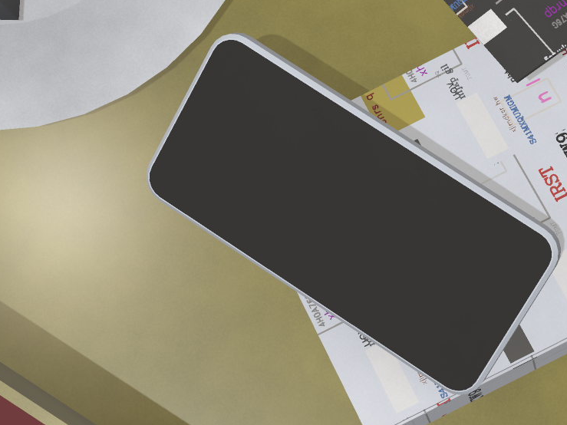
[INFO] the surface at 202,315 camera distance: 31 in
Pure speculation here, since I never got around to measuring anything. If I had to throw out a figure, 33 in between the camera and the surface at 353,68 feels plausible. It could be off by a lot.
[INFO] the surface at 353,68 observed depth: 32 in
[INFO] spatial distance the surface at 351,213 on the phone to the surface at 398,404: 3 in
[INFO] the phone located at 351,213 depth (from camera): 28 in
